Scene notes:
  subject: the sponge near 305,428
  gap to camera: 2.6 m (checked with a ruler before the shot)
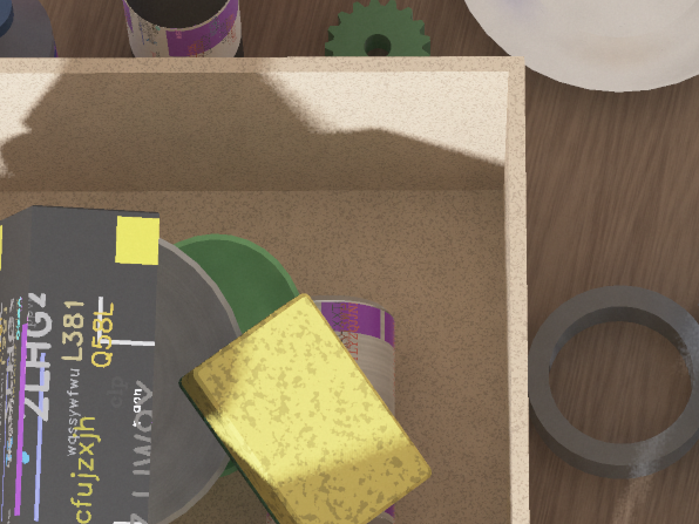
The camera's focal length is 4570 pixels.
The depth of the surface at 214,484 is 2.74 m.
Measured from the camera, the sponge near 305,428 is 2.6 m away.
